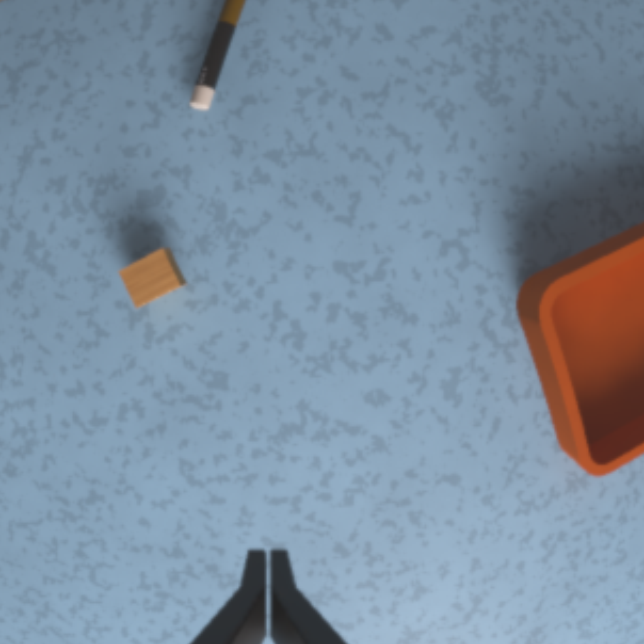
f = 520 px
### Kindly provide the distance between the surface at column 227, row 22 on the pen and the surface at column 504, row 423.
25 centimeters

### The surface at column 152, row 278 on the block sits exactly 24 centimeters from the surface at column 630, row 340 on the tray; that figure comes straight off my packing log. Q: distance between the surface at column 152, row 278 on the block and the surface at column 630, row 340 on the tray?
24 centimeters

